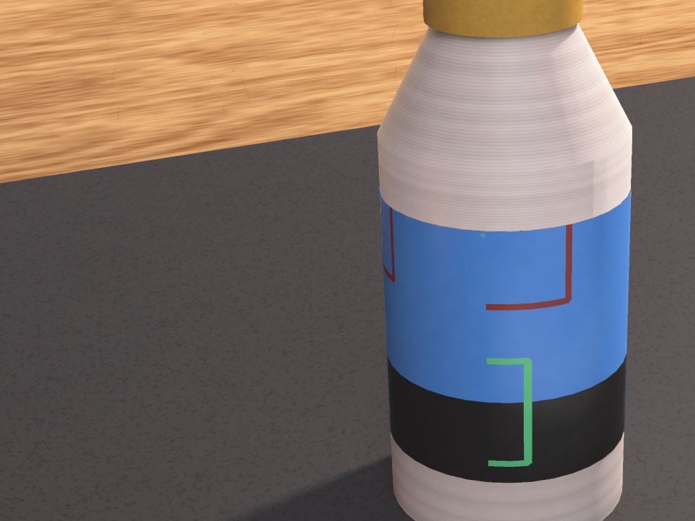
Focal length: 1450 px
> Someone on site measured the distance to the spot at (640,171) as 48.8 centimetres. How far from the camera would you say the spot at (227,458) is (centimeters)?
Roughly 33cm
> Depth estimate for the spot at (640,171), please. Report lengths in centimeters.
48.8cm
